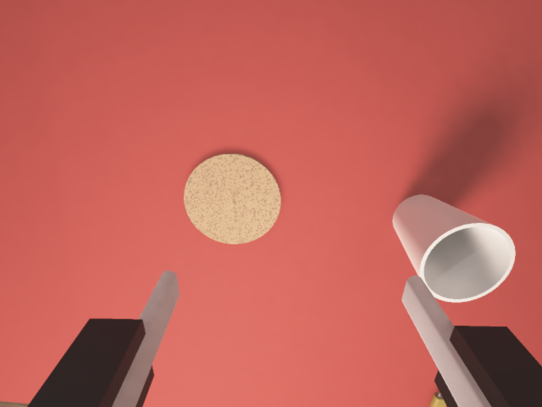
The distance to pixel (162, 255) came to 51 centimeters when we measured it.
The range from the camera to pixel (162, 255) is 51 centimeters.
